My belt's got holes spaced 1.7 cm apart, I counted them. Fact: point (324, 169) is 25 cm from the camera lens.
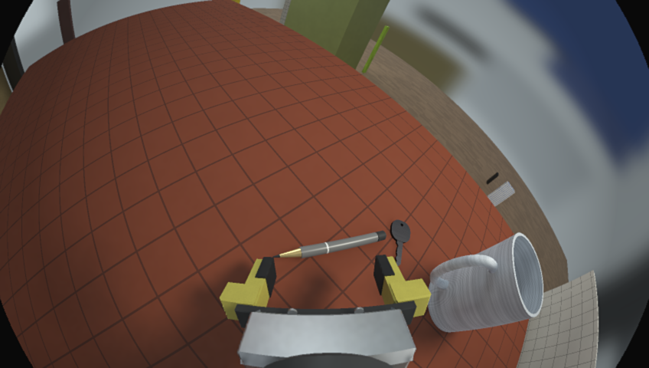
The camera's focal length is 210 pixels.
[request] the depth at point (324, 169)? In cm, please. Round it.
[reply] 25 cm
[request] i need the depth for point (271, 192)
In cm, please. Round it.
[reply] 21 cm
